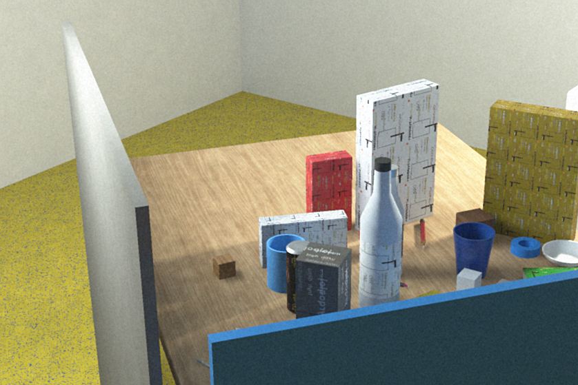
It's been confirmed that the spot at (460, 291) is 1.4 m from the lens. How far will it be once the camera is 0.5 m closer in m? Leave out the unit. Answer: 0.9
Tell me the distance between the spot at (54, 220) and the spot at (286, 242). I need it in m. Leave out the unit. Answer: 2.21
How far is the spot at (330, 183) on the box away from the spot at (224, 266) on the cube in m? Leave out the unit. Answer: 0.31
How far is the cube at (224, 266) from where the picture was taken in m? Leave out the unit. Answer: 2.04
